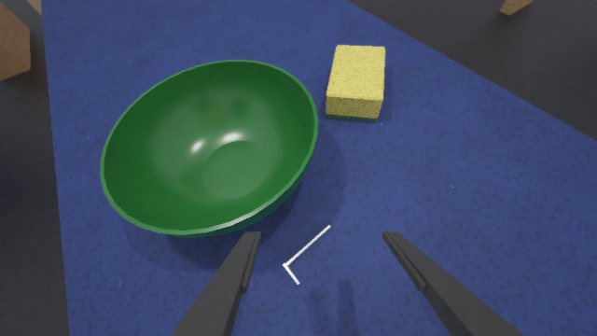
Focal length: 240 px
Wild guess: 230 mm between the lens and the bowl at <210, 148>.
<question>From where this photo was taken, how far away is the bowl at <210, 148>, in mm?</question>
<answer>280 mm</answer>
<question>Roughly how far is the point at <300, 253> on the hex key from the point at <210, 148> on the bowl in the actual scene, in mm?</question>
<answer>161 mm</answer>
